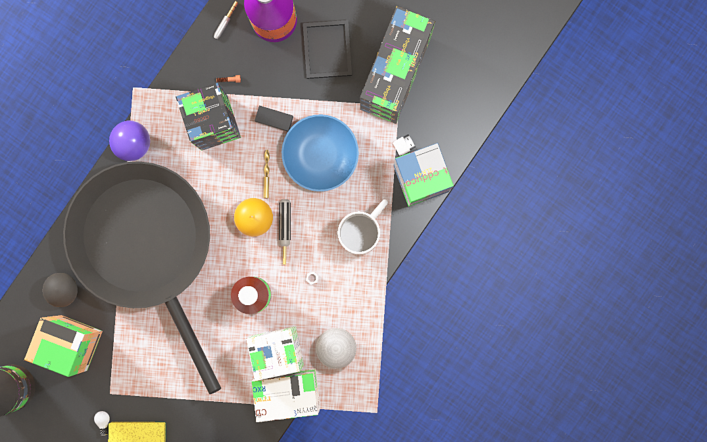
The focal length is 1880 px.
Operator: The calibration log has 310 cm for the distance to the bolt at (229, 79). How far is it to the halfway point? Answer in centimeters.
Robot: 155
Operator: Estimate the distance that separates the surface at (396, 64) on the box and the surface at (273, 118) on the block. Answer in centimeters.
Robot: 28
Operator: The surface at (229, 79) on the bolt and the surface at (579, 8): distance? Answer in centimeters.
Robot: 94
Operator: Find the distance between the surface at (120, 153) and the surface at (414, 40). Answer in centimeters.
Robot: 53
